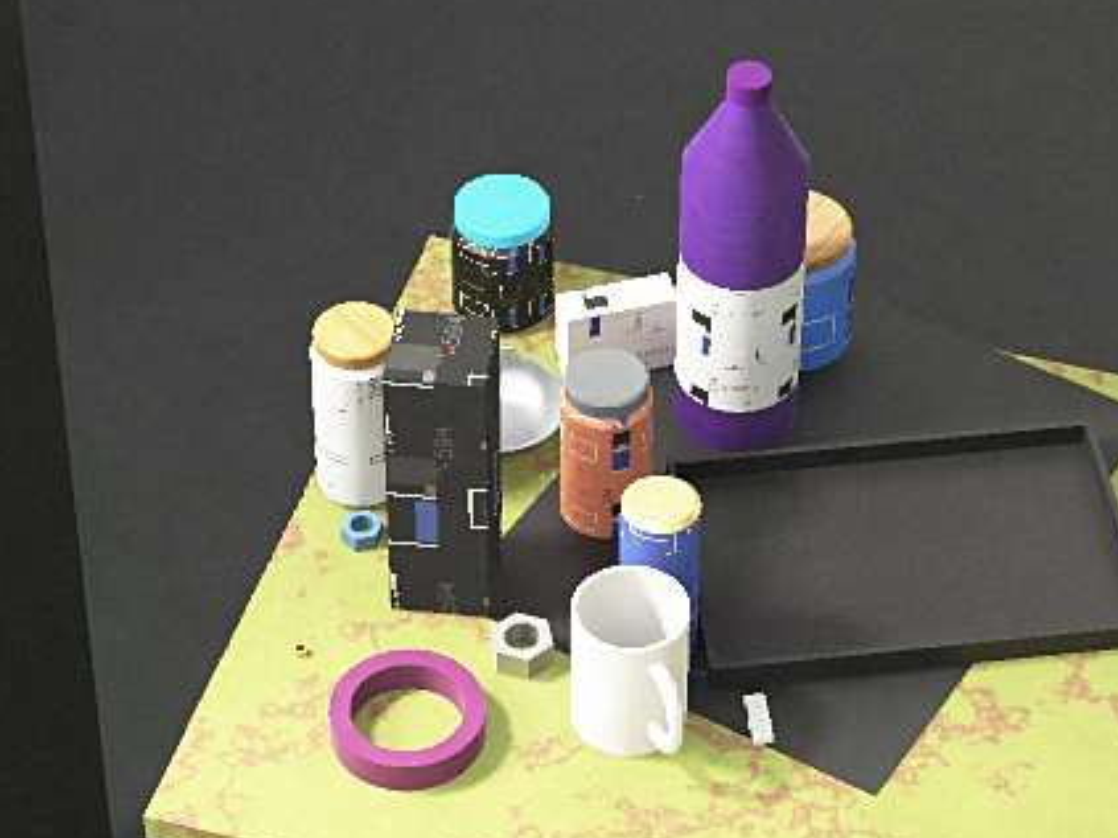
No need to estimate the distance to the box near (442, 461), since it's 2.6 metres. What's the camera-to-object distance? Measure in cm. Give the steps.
Distance from the camera = 260.0 cm (from the question)
There's nothing to calculate: the depth is 260.0 cm.
